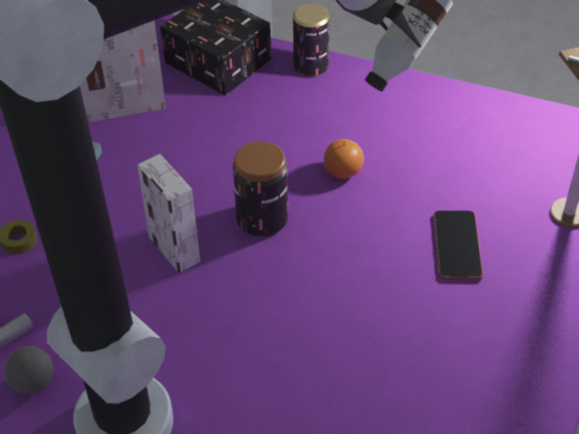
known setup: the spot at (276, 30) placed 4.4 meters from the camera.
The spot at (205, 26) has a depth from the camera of 2.4 meters.
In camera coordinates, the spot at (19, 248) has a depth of 2.1 meters.
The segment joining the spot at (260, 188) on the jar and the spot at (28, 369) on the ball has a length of 0.5 meters.
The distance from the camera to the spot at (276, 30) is 4.4 meters.
